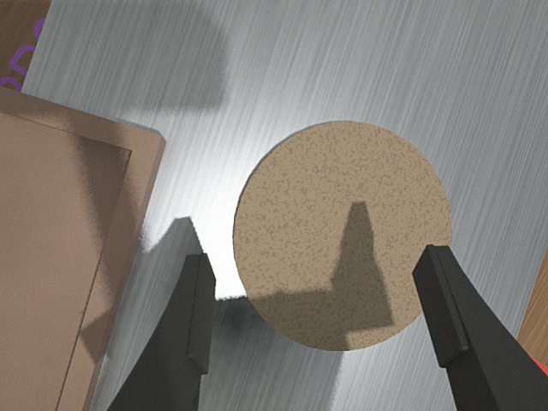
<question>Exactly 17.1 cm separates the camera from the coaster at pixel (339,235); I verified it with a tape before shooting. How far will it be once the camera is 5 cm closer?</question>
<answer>12.1 cm.</answer>
